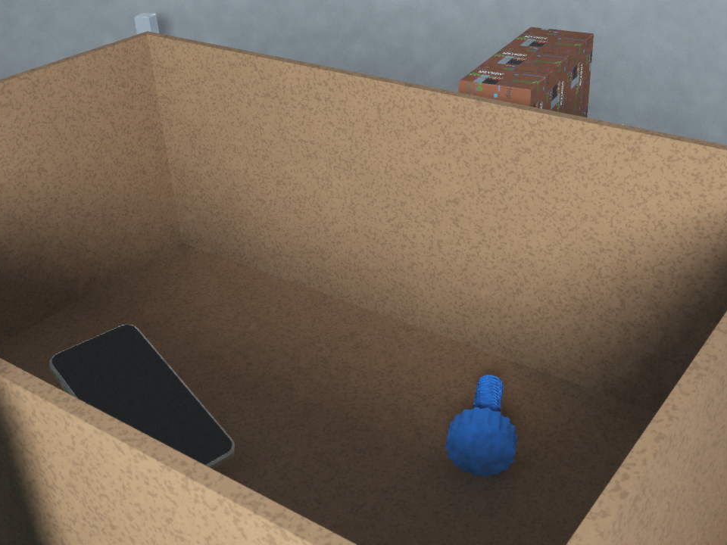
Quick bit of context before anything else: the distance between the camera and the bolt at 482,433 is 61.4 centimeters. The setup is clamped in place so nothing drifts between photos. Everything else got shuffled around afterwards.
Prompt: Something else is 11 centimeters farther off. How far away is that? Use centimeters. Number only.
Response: 72.4

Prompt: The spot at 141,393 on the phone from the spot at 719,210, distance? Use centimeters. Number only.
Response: 41.4

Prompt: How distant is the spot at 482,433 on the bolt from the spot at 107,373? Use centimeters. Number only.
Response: 27.2

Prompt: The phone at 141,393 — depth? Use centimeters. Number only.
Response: 65.7

